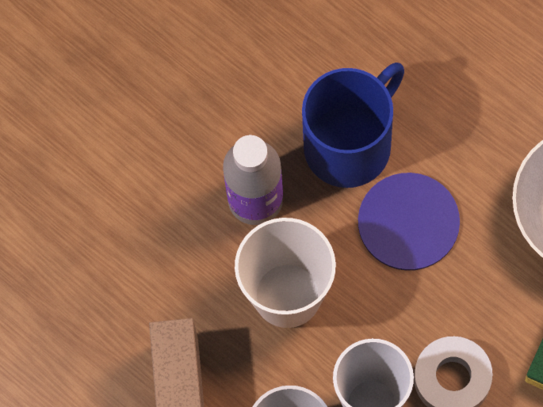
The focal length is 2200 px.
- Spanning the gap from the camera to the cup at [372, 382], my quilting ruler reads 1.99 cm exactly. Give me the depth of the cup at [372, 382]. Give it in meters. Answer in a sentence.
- About 1.99 m, going by the photo. Is 1.99 cm a typo?
